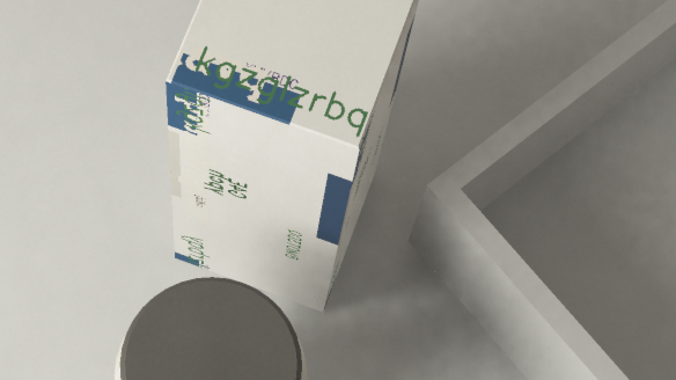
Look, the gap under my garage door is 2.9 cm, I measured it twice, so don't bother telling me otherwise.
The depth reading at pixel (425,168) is 83.4 cm.
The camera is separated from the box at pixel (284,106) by 61.9 cm.
